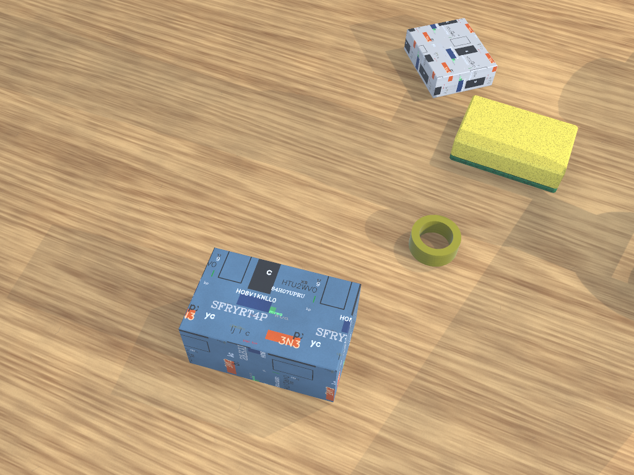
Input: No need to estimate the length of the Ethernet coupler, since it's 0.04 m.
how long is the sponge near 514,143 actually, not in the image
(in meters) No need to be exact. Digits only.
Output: 0.11
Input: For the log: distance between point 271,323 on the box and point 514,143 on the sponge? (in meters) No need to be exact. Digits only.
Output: 0.33
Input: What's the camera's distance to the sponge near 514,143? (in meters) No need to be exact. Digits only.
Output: 0.68
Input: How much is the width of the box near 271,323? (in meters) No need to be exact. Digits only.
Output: 0.13
